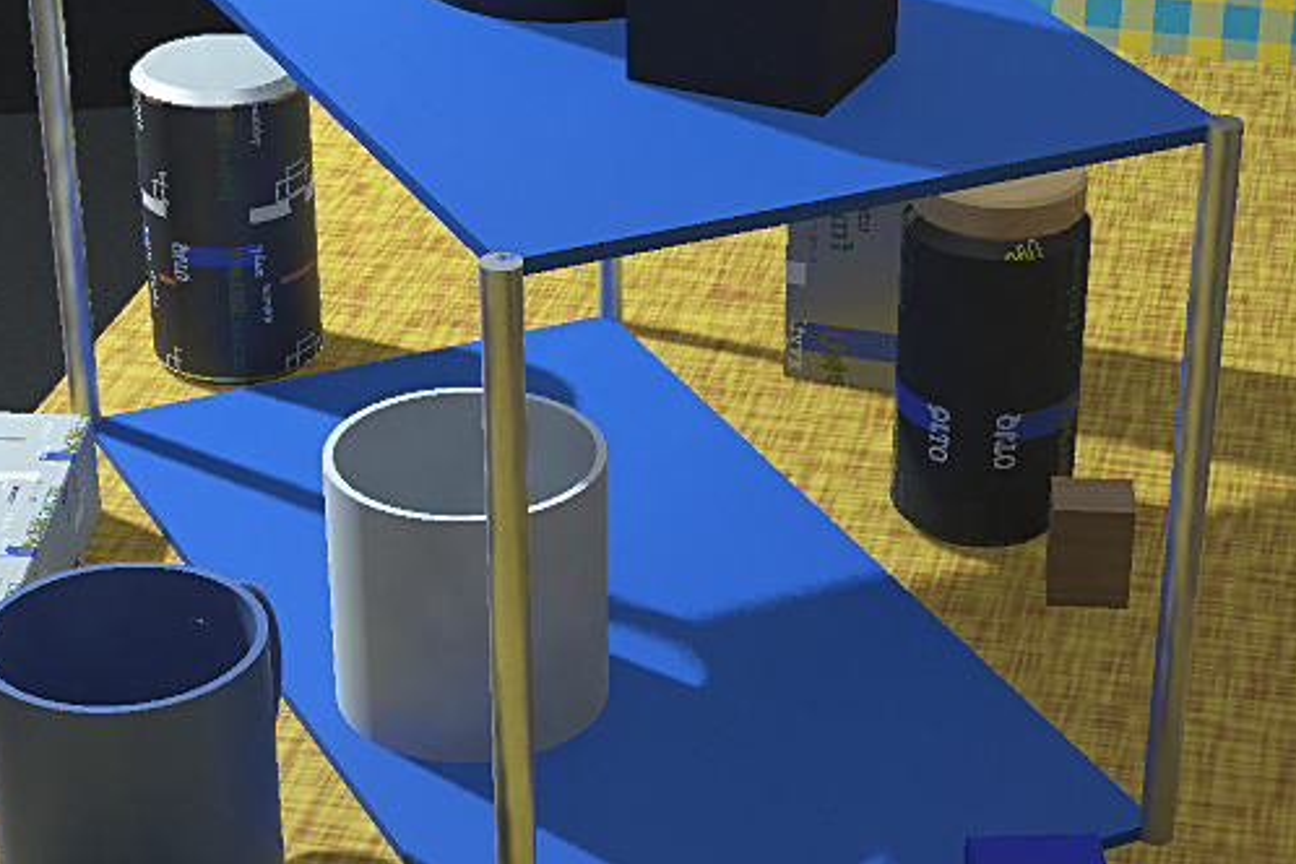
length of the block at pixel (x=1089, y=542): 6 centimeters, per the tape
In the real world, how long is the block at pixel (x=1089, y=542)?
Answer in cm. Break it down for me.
True size = 6.0 cm, as given
So the length is 6.0 cm.
